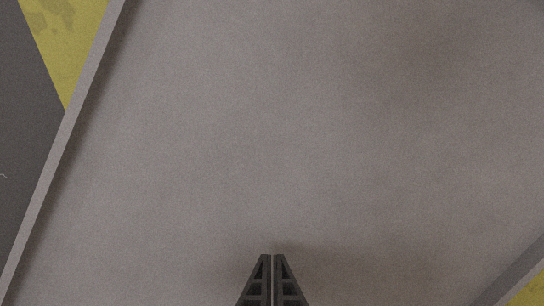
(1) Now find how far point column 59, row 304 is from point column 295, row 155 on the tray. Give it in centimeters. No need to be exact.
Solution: 12 centimetres.
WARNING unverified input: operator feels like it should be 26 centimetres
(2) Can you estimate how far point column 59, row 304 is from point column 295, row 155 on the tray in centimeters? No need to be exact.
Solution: 12 centimetres.
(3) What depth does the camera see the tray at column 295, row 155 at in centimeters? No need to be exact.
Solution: 13 centimetres.
